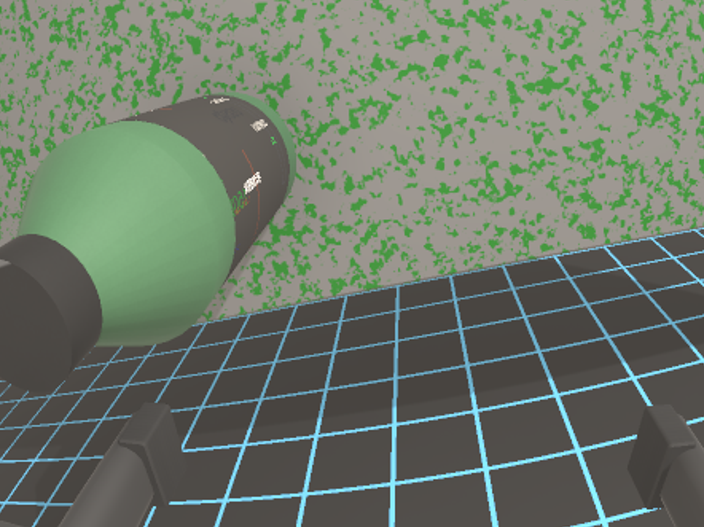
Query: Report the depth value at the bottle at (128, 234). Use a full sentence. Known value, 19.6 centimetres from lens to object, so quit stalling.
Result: The camera sees the bottle at (128, 234) at a depth of 19.6 centimetres.
